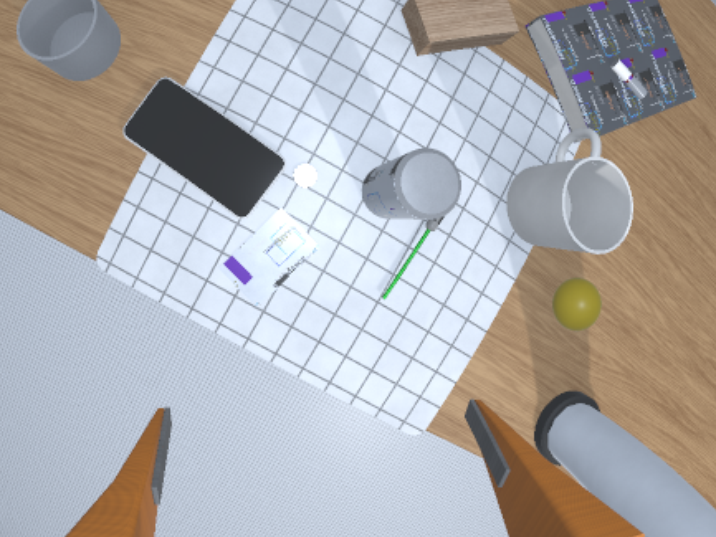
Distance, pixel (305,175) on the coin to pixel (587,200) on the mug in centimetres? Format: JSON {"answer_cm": 29.9}
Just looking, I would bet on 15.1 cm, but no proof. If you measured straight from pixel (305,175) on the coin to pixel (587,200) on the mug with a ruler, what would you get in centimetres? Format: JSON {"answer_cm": 29.9}
